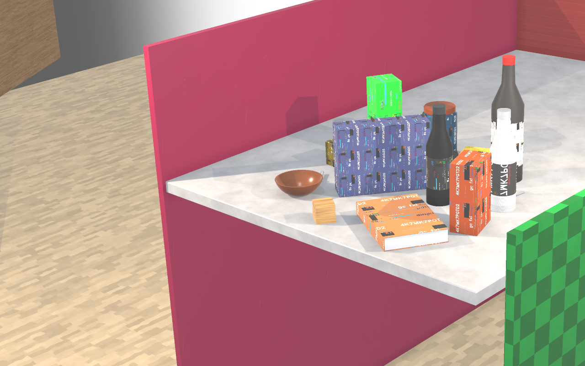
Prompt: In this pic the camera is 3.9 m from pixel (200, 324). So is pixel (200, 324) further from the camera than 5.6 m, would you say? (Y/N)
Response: N.

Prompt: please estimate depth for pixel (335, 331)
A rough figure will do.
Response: 4.5 m.

